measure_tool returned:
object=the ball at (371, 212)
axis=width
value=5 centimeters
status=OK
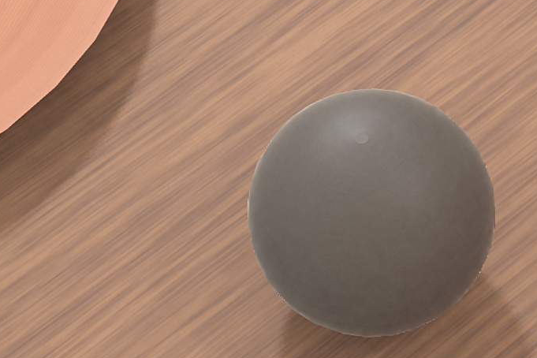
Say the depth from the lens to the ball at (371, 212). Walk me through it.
Real size = 5.0 cm (your figure)
Opposite edges: (247, 212), (494, 212)
Size in the image = 494 - 247 = 247 px
Focal length ~ 1680 px
Depth = focal length * real size / size in the image = 1680 * 5.0 / 247 = 34.0 cm
